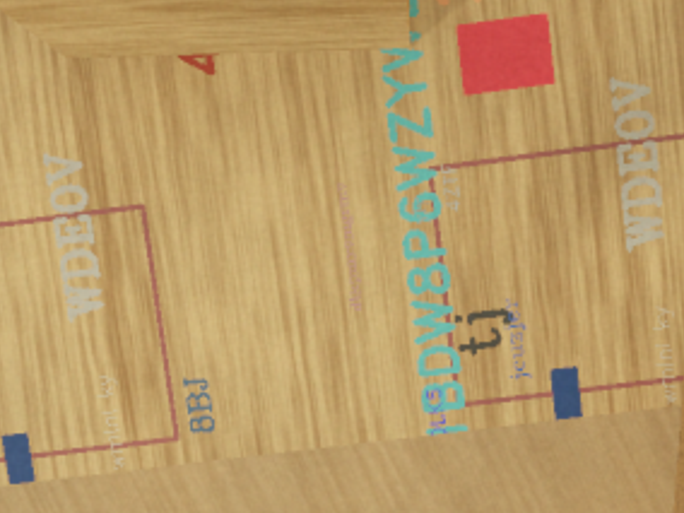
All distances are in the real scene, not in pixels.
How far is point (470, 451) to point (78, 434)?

about 10.7 centimetres

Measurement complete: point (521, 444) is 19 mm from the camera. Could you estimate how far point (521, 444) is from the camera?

That 19 mm doesn't fit this picture. I'd estimate 18.7 centimetres.

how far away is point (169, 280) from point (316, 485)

about 6.8 centimetres

